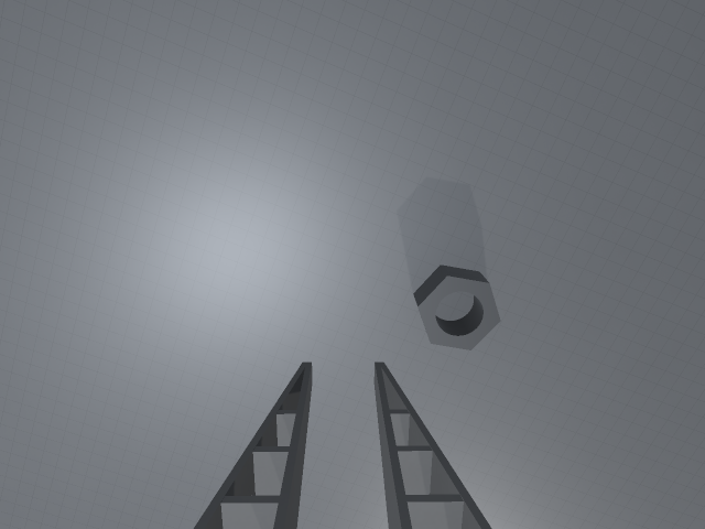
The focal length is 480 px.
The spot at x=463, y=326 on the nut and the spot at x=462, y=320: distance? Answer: 0.8 cm
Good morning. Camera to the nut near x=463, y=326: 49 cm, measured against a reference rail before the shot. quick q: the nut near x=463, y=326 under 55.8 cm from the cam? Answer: yes
